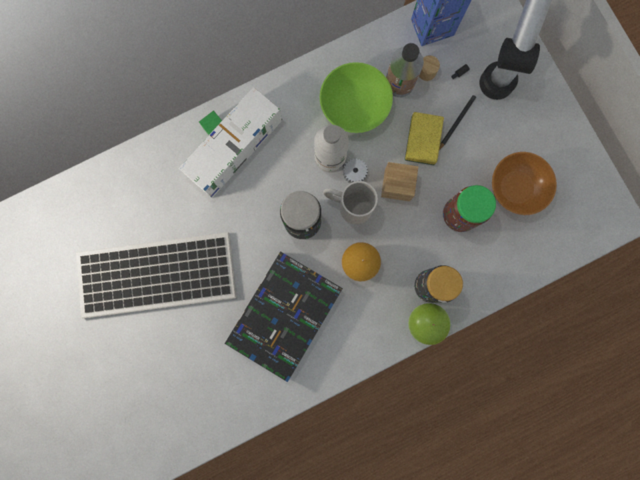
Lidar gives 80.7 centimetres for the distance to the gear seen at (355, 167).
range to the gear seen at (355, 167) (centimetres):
80.7
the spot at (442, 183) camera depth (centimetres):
82.1
